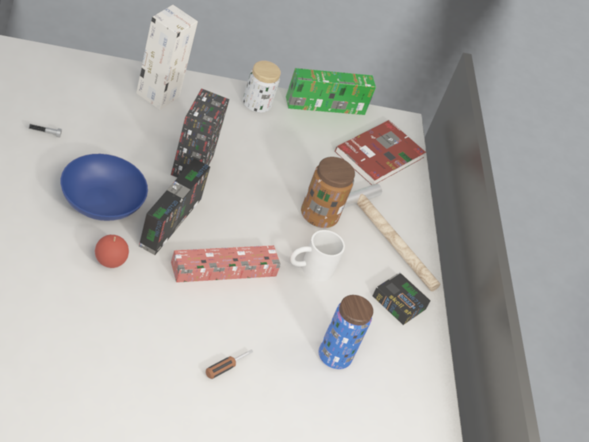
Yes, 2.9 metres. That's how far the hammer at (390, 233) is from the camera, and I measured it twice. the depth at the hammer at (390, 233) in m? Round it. 2.9
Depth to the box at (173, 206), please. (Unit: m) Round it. 2.7
